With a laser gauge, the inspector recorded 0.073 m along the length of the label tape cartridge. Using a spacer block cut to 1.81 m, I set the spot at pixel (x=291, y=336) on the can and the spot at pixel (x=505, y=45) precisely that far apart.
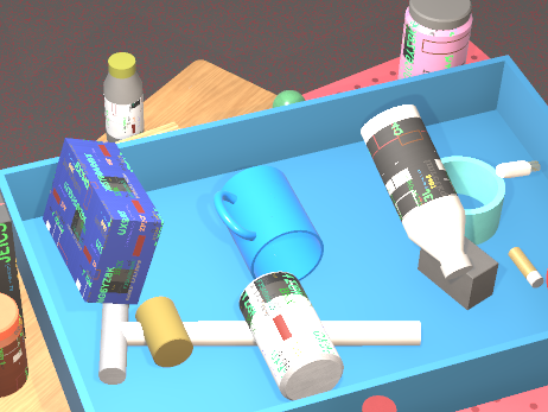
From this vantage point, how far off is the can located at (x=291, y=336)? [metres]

1.48

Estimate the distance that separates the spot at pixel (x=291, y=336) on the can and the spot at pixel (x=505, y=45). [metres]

1.81

